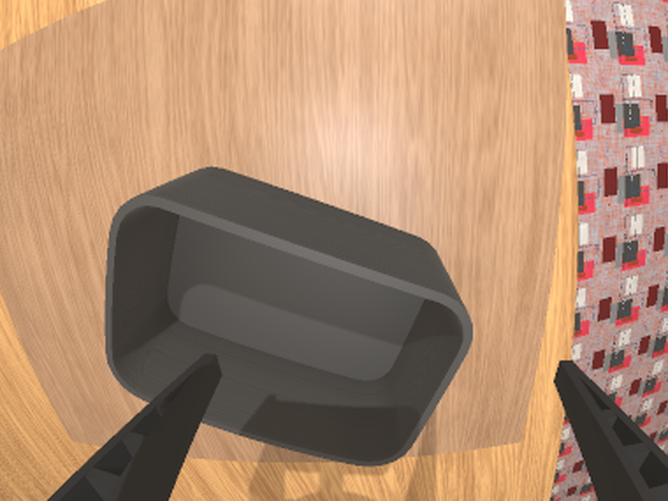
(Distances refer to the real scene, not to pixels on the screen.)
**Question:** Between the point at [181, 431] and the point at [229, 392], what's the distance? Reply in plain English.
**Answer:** roughly 4.8 inches

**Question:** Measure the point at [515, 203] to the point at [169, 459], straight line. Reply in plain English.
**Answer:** Just about 7.5 inches.

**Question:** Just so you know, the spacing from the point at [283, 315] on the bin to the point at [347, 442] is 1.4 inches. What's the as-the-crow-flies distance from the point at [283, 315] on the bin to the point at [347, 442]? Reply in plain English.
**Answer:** No need to estimate: it's 1.4 inches.

